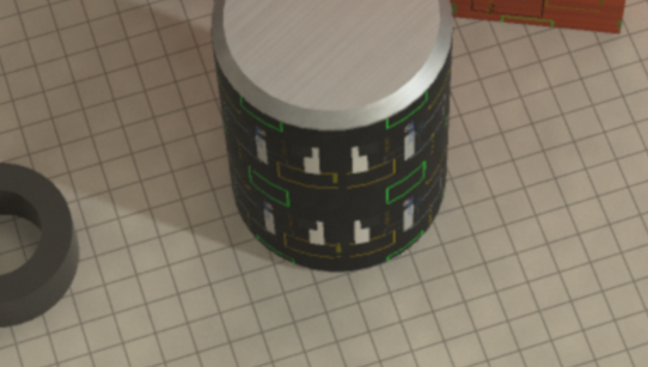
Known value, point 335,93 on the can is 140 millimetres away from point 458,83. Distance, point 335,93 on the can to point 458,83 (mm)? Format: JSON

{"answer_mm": 140}

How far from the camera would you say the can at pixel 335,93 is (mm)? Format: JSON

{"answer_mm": 726}

